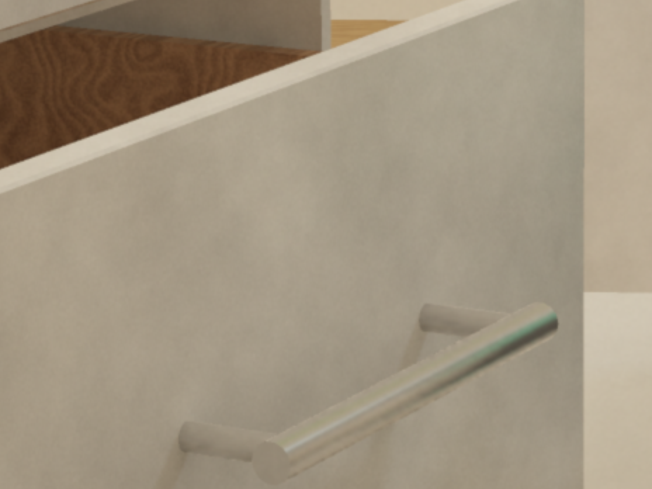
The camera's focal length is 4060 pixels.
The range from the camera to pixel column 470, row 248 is 1.13 m.
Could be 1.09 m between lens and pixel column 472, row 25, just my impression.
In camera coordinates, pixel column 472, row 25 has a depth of 1.12 m.
